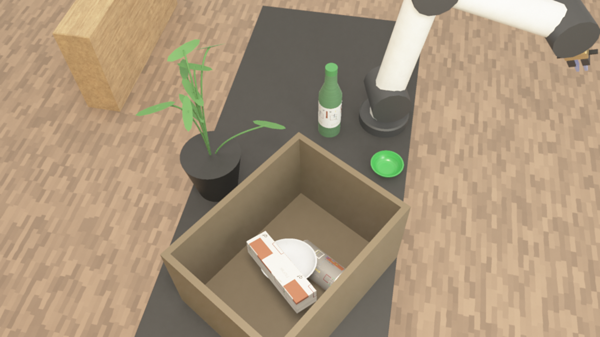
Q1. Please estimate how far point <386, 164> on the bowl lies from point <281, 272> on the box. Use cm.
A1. 47.5 centimetres

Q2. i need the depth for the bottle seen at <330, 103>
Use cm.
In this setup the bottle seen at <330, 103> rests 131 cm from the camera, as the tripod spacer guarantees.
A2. 131 centimetres

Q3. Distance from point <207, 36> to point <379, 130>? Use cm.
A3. 148.9 centimetres

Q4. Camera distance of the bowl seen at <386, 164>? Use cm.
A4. 135.5 centimetres

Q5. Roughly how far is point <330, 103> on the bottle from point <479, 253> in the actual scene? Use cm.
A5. 93.9 centimetres

